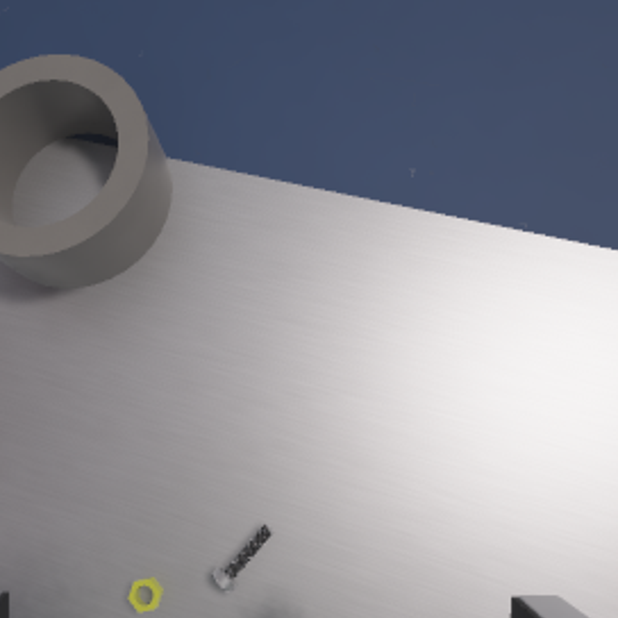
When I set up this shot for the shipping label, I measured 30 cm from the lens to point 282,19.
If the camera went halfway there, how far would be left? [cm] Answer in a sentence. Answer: That would be 15 cm.
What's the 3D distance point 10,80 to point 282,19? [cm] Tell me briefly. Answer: Straight line: 12.9 cm.
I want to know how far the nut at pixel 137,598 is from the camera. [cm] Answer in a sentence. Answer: The camera is 22.7 cm from the nut at pixel 137,598.
